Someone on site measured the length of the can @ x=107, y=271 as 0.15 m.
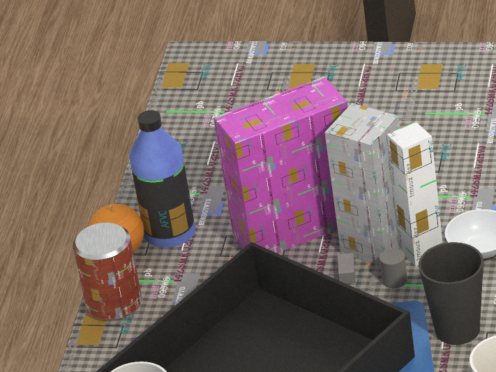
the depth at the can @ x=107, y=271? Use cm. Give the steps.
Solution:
True size = 15.0 cm, as given
Edge pixels: (97, 223), (117, 319)
Size in pixels = √((117 − 97)² + (319 − 223)²) = 98 px
Focal length ≈ 2770 px
Distance from the camera = focal length × true size / size in pixels = 2770 × 15.0 / 98 = 424.0 cm
